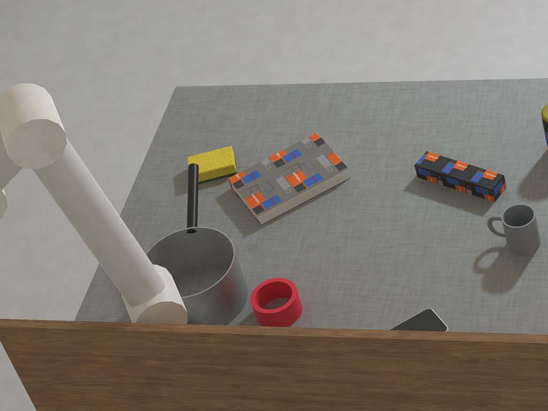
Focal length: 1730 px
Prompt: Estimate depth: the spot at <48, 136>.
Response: Somewhere near 2.92 m.

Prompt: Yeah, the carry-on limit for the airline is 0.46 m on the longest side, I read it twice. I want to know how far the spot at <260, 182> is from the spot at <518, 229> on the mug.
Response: Close to 0.63 m.

